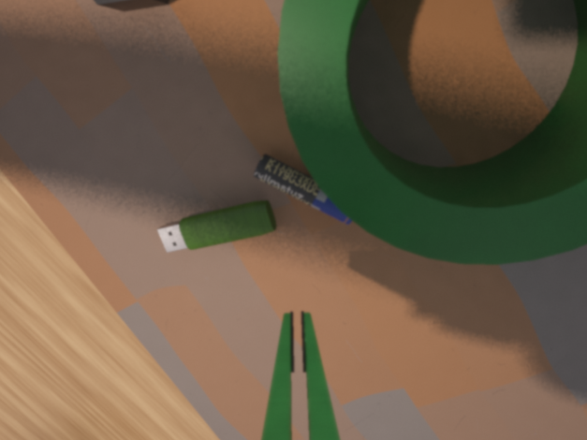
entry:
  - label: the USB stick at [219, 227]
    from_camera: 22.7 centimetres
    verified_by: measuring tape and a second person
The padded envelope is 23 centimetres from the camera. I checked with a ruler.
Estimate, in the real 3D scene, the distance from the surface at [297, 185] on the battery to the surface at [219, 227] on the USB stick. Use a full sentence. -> The surface at [297, 185] on the battery and the surface at [219, 227] on the USB stick are 5.5 centimetres apart.
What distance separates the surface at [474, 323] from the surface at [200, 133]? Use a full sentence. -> The 3D distance between the surface at [474, 323] and the surface at [200, 133] comes to 20.6 centimetres.
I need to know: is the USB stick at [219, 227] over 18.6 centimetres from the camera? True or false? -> true
